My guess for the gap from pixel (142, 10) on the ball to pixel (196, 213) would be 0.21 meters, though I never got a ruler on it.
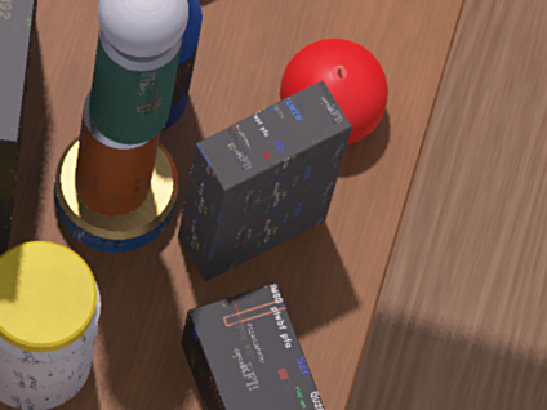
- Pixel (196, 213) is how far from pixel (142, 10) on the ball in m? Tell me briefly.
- About 0.28 meters apart.
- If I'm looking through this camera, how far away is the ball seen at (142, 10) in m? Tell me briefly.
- 2.81 meters or so.
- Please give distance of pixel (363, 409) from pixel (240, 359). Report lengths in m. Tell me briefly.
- ~0.98 meters
